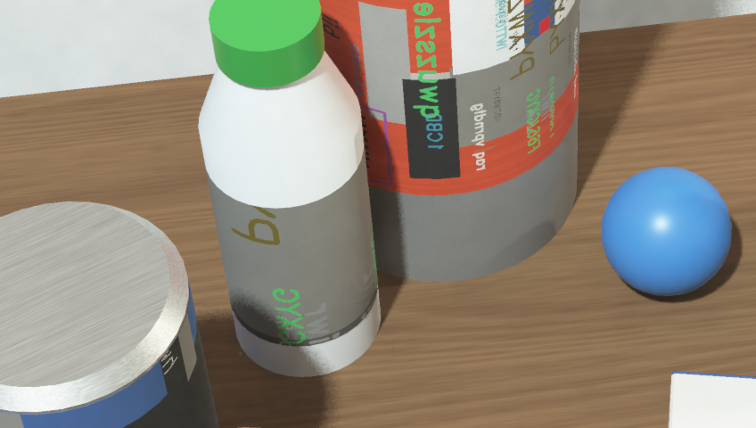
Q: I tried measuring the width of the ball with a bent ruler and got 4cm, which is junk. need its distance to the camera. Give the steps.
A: Actual size ≈ 3.9 cm
Edge pixels: (602, 231), (731, 231)
Size in the image = 731 - 602 = 129 px
Focal length ≈ 1980 px
Depth = focal length * actual size / size in the image = 1980 * 3.9 / 129 = 59.9 cm
